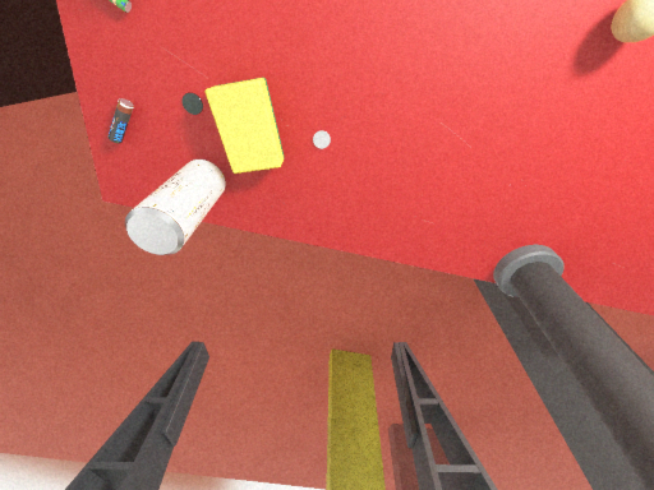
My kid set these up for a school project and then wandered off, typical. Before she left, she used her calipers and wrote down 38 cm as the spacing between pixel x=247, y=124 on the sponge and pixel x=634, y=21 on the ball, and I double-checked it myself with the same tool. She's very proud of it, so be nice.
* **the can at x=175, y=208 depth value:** 28.8 cm
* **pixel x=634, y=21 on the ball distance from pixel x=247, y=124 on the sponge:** 38 cm
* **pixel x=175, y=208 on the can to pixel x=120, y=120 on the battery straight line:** 15.8 cm
